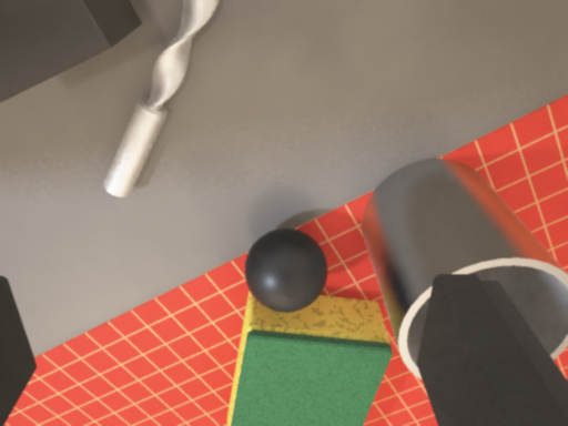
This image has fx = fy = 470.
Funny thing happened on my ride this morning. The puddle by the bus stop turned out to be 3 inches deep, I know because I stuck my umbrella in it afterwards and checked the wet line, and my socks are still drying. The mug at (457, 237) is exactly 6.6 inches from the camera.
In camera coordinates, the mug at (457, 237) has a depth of 6.6 inches.
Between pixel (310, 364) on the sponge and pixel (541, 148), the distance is 6 inches.
